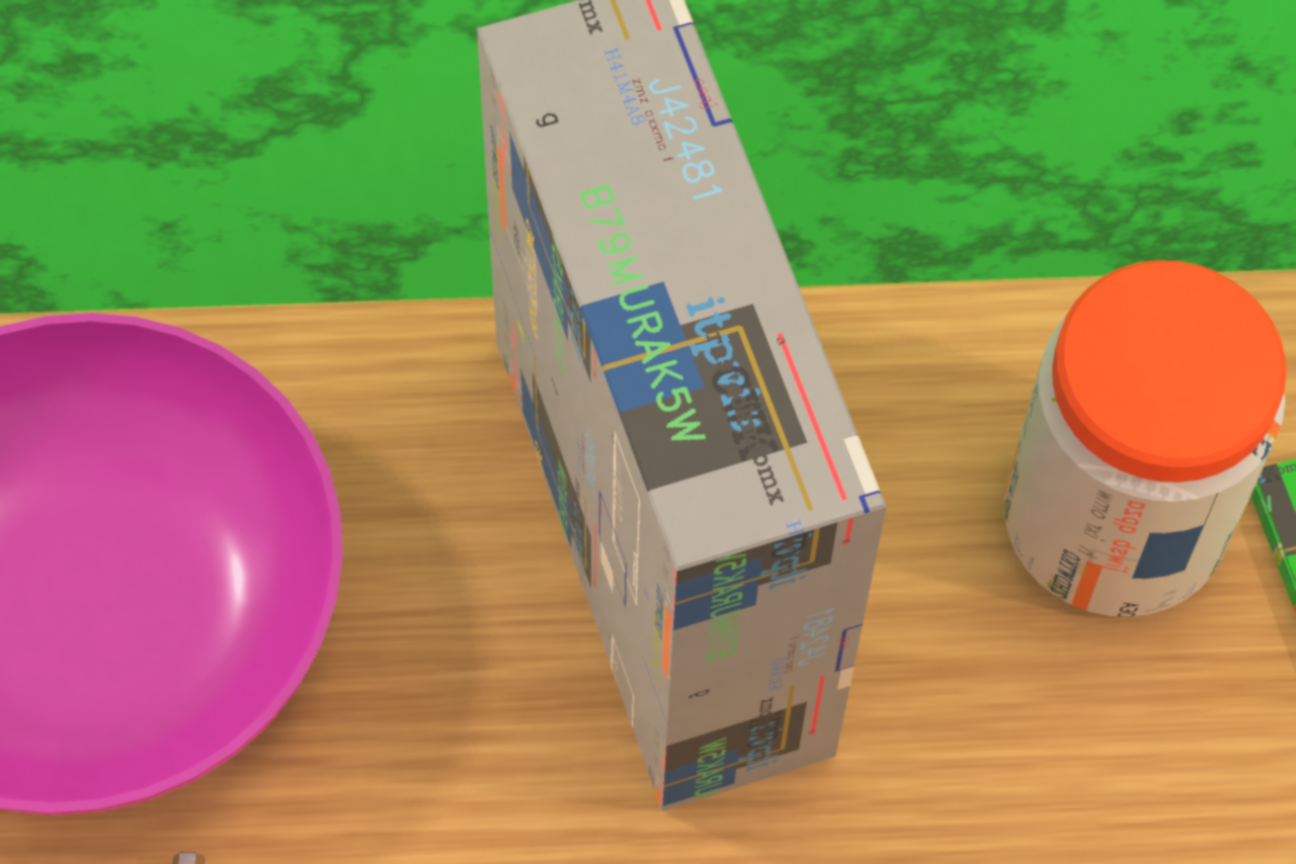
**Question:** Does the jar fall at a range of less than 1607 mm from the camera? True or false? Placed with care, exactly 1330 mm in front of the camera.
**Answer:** true

